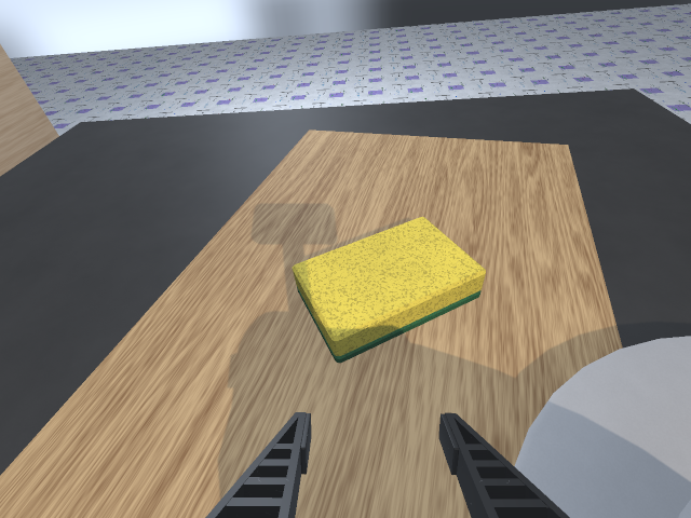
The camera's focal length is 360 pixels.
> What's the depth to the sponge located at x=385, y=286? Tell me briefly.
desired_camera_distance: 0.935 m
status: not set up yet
Approximately 0.215 m.
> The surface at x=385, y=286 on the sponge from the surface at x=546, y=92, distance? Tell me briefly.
approx 2.591 m
